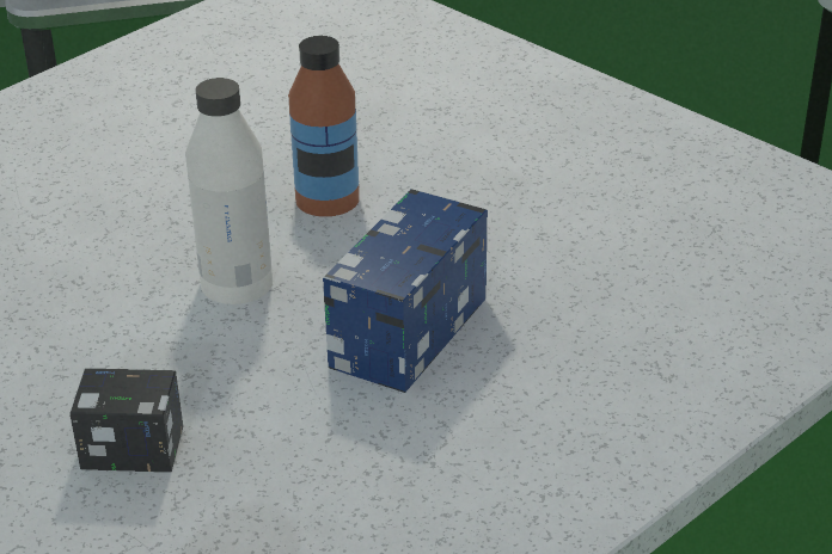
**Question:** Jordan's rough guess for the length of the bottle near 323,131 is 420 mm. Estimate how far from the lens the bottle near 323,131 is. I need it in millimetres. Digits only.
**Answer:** 1288

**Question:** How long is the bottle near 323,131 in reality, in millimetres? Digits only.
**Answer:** 139

